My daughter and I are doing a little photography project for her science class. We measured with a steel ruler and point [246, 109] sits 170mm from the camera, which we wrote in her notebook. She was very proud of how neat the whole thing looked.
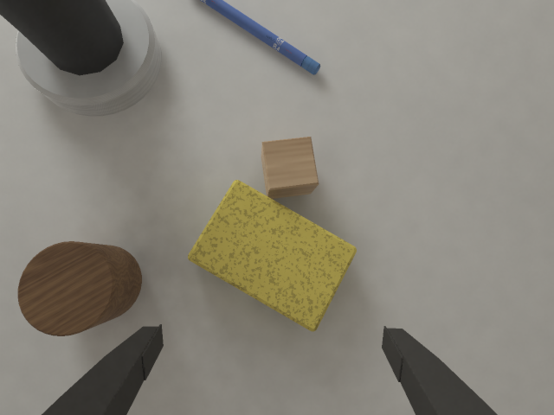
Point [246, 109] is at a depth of 170mm.
